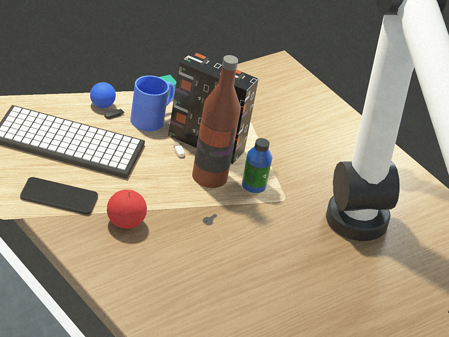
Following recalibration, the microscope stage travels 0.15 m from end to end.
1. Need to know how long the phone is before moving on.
0.15 m
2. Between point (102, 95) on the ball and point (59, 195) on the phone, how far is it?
0.32 m
